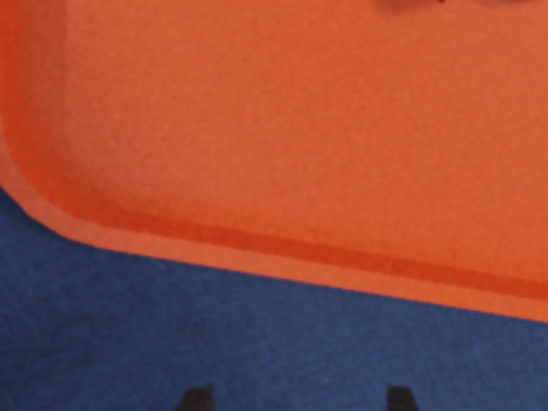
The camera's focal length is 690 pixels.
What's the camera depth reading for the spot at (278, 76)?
21.5 centimetres.
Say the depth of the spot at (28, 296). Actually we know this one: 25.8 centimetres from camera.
25.8 centimetres.
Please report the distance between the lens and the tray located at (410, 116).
21.5 centimetres.
